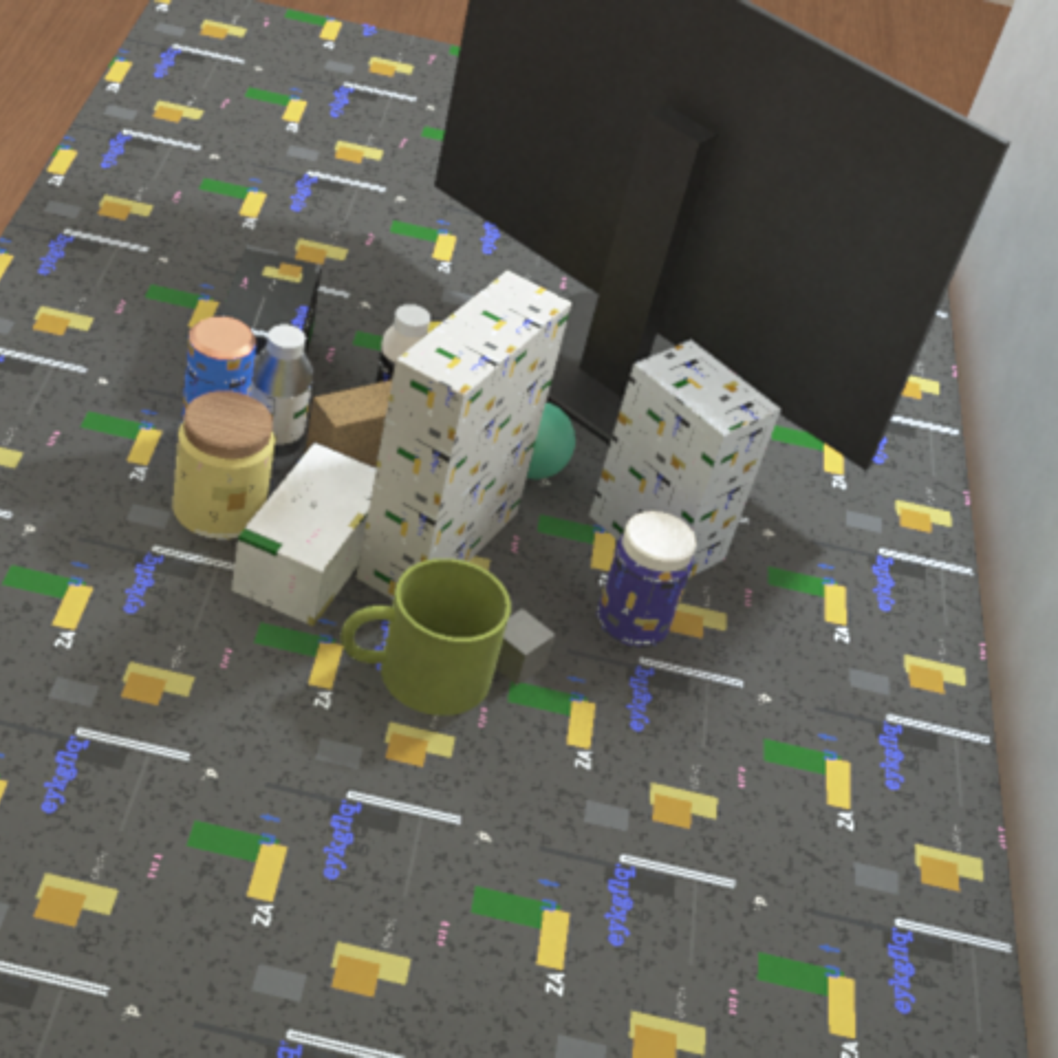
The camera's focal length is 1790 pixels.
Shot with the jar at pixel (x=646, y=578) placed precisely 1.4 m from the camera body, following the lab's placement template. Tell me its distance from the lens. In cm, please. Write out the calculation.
Depth = 140.0 cm (your figure)
There's nothing to calculate: the depth is 140.0 cm.
